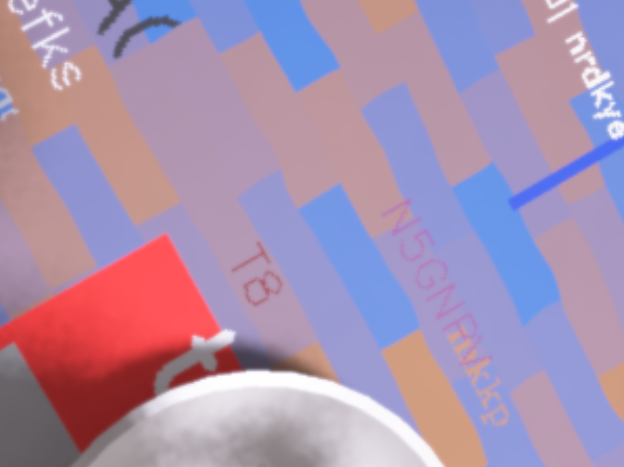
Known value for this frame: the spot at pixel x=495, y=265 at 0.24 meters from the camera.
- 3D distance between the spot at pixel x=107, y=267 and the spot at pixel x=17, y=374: 0.04 meters
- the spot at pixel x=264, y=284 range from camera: 0.22 meters
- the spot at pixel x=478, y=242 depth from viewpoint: 0.24 meters
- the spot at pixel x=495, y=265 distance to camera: 0.24 meters
